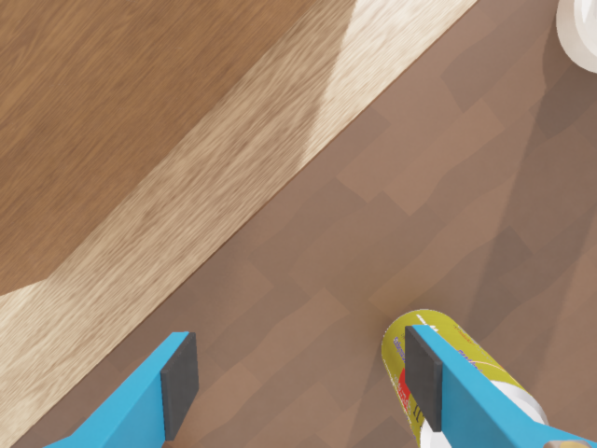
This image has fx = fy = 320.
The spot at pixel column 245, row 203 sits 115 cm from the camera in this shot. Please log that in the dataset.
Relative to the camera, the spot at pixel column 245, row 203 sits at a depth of 115 cm.
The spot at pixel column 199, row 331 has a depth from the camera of 36.1 cm.
